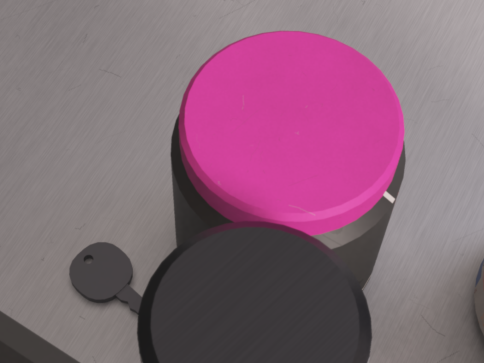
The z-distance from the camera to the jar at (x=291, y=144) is 34.6 centimetres.
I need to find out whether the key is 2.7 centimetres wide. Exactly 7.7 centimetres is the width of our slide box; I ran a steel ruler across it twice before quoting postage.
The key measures 2.6 centimetres across.
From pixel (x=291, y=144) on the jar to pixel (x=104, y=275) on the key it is 11.7 centimetres.
